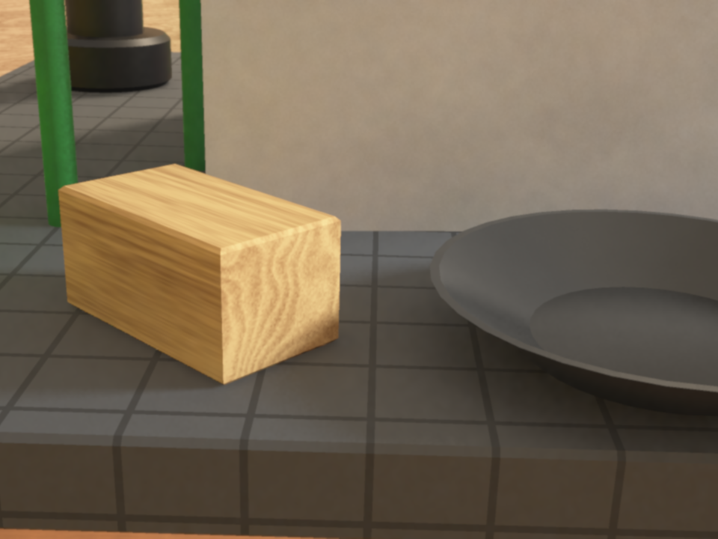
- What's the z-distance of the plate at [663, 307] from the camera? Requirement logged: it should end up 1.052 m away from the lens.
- about 0.347 m
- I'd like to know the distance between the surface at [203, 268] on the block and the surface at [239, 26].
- about 0.145 m
